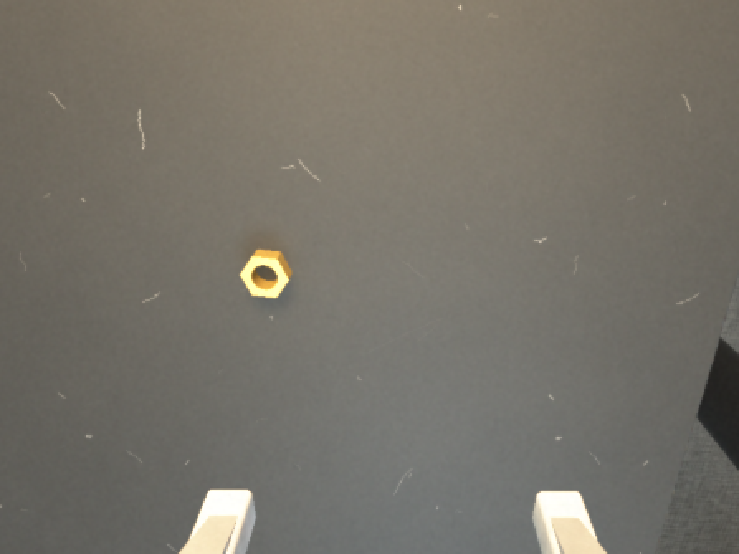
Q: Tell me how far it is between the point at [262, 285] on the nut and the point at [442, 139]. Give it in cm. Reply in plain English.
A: Straight-line distance, the point at [262, 285] on the nut to the point at [442, 139]: 9 cm.
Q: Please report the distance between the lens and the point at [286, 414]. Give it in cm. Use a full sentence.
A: The range from the camera to the point at [286, 414] is 25 cm.
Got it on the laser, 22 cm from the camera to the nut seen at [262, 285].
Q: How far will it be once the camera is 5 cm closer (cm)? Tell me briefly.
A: That comes to 17 cm.
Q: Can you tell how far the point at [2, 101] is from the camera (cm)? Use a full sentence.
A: The point at [2, 101] has a depth from the camera of 20 cm.
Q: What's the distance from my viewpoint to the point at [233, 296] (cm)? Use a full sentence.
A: The z-distance from the camera to the point at [233, 296] is 23 cm.
